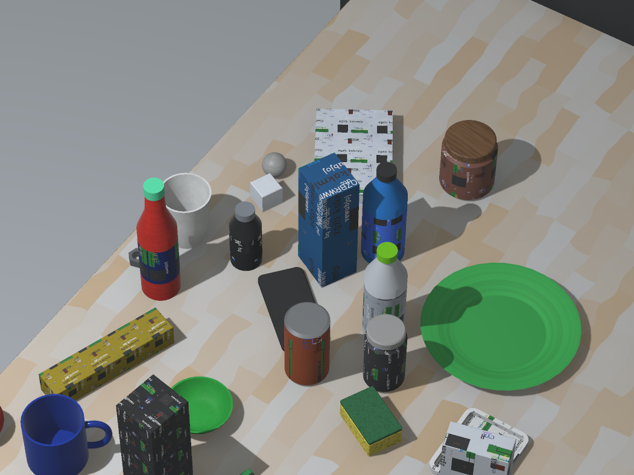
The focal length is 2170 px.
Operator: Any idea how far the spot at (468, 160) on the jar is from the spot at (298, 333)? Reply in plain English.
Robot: The direct distance between the spot at (468, 160) on the jar and the spot at (298, 333) works out to 44 cm.
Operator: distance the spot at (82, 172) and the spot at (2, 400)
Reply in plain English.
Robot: The direct distance between the spot at (82, 172) and the spot at (2, 400) works out to 143 cm.
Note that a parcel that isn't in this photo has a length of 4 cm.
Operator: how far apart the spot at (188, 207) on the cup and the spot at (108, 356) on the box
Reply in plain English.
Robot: The distance from the spot at (188, 207) on the cup to the spot at (108, 356) on the box is 31 cm.
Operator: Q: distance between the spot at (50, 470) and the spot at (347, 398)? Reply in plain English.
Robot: Between the spot at (50, 470) and the spot at (347, 398), the distance is 43 cm.
